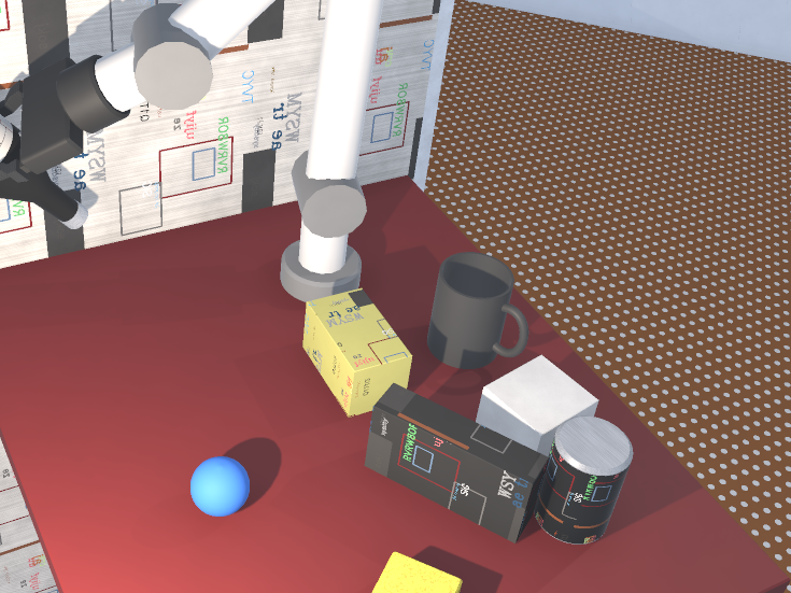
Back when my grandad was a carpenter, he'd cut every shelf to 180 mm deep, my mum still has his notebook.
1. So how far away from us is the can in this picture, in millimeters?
That's 1018 mm.
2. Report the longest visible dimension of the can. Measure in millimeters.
I make the can about 125 mm.
